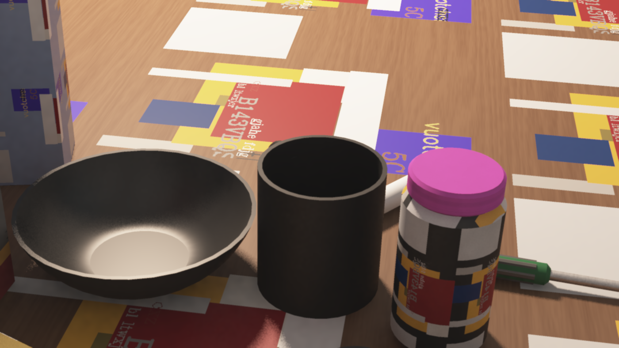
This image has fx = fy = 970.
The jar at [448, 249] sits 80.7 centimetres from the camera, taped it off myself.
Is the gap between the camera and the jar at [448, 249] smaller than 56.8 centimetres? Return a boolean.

false

